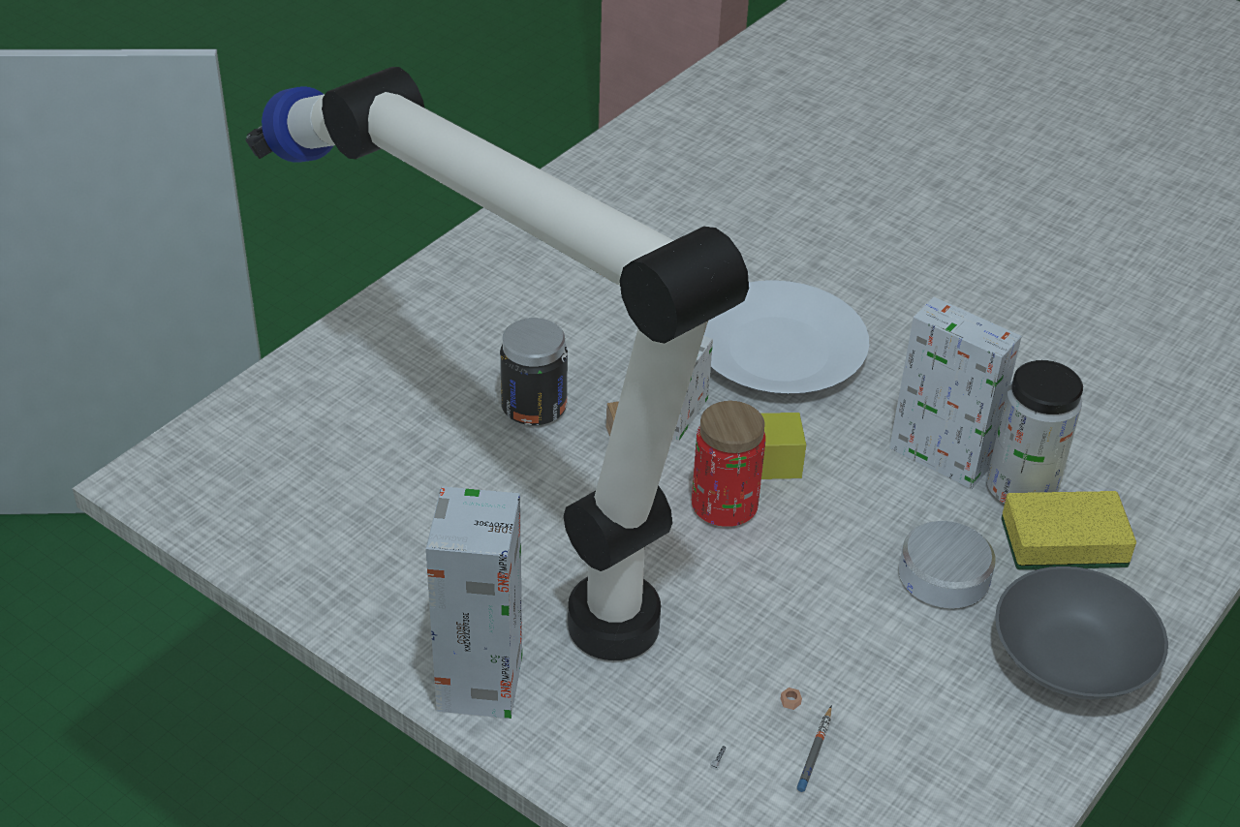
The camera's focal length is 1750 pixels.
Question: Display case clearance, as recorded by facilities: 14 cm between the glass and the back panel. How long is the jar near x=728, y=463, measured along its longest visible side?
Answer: About 12 cm.

